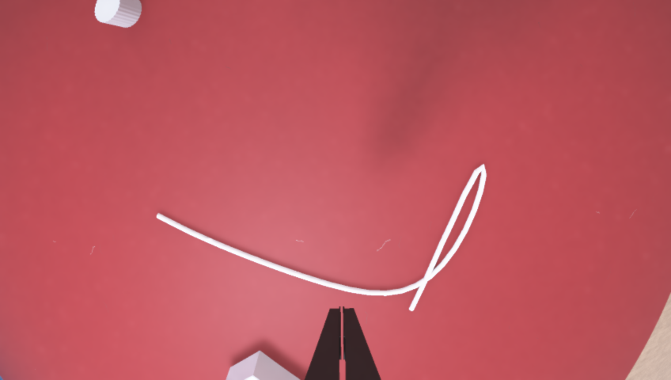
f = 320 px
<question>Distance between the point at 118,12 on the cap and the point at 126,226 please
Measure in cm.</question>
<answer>Estimated: 15.9 centimetres.</answer>
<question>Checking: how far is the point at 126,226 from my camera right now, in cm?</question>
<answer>I'd say 21.5 centimetres.</answer>
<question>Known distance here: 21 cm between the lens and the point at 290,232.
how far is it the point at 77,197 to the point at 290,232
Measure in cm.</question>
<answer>Straight line: 18.6 centimetres.</answer>
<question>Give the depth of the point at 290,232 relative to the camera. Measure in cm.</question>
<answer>21 centimetres from the camera.</answer>
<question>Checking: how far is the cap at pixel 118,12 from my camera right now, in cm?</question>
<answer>14.3 centimetres from the camera.</answer>
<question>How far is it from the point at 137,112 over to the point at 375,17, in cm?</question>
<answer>Straight line: 16.8 centimetres.</answer>
